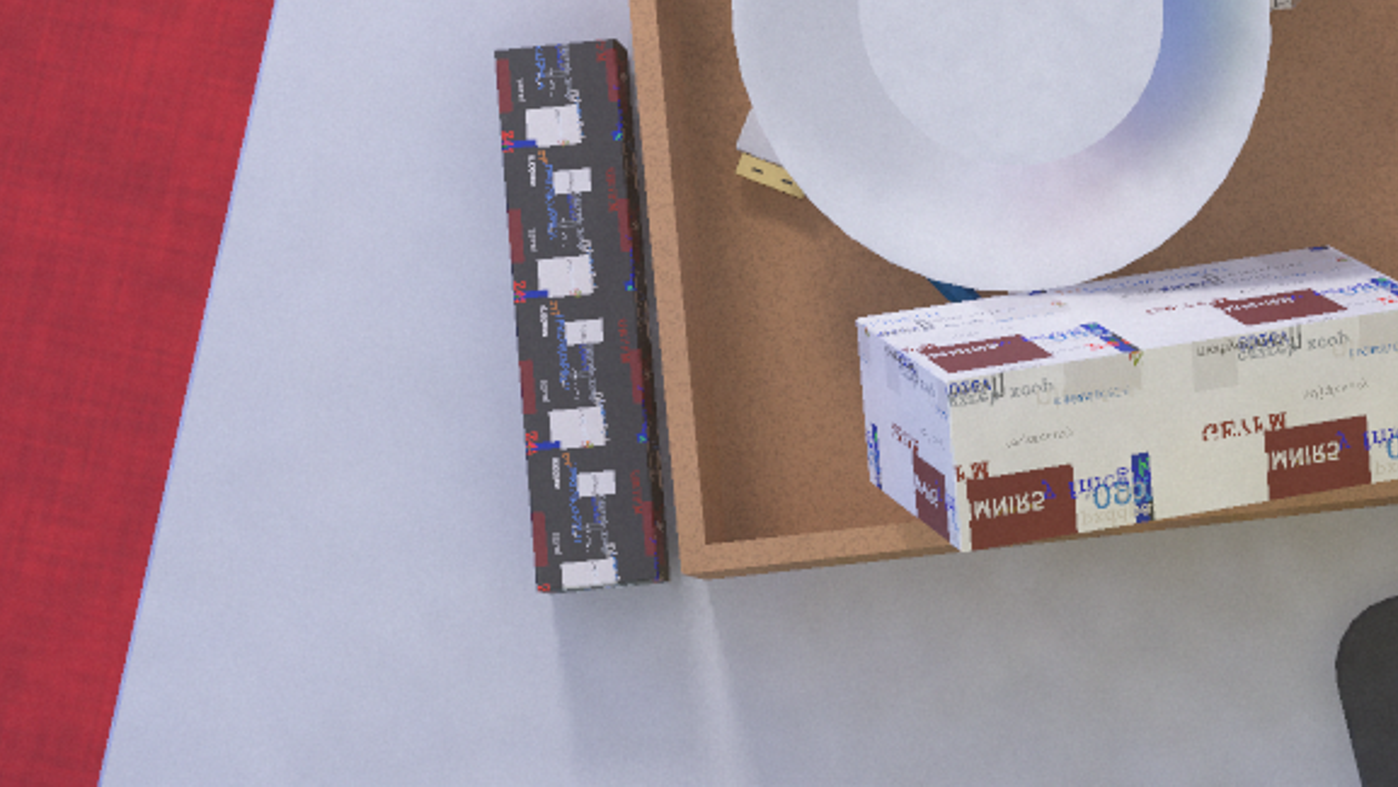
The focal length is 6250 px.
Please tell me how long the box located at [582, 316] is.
0.19m

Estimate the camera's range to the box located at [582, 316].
2.21m

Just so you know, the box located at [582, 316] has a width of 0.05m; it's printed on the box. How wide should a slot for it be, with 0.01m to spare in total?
0.06m

